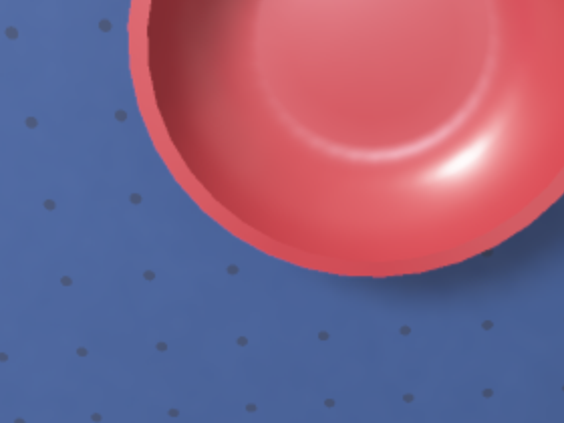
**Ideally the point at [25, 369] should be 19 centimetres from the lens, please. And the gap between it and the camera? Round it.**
~18 centimetres

